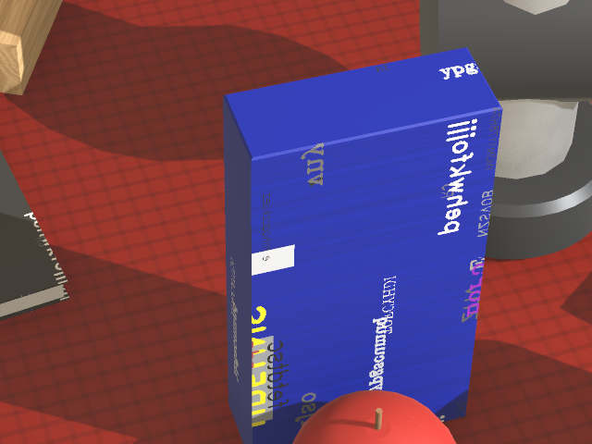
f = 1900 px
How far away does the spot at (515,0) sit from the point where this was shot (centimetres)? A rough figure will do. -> 80 centimeters
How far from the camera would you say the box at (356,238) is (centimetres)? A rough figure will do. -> 71 centimeters
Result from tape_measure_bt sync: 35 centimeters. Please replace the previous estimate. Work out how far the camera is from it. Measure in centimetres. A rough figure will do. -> 35 centimeters
